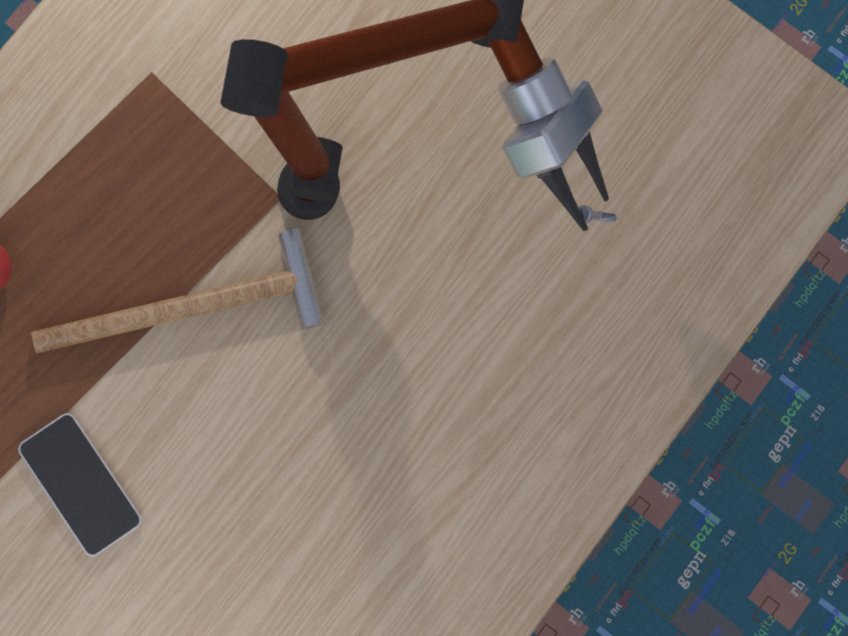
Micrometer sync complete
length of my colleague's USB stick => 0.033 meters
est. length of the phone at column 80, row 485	0.15 meters.
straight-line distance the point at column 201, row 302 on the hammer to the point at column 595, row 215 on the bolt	0.44 meters.
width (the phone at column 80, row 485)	0.07 meters.
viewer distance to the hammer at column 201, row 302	2.07 meters.
